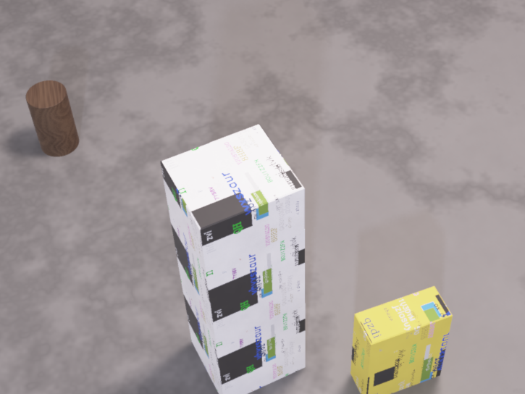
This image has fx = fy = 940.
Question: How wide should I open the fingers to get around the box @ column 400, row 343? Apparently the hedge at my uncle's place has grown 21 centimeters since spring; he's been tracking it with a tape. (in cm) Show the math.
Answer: Depth: about 72.0 cm
Opposite edges: (351, 361), (450, 325)
Apparent size = sqrt((450 - 351)^2 + (361 - 325)^2) = 105 px
Real size = depth * apparent size / focal length = 72.0 * 105 / 940 = 8.0 cm
